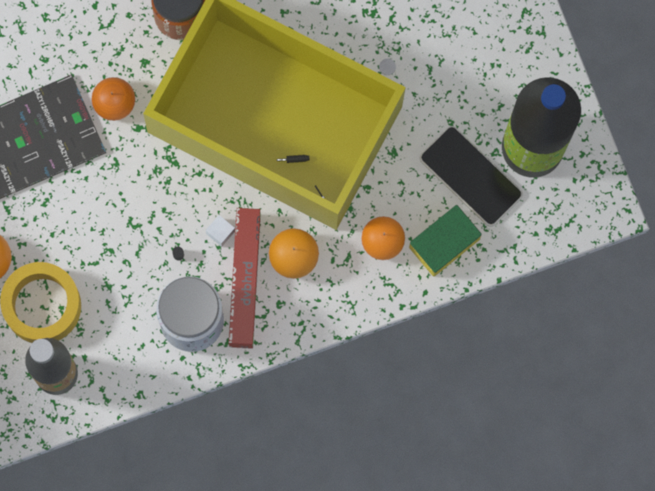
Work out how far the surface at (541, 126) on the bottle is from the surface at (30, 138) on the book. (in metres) roughly 0.74 m
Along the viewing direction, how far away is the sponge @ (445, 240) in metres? roughly 3.75 m
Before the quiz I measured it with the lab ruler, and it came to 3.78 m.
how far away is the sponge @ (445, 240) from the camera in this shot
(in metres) 3.78 m
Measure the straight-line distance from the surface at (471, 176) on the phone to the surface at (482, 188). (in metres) roughly 0.02 m
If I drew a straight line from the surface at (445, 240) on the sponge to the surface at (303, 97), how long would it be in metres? roughly 0.29 m
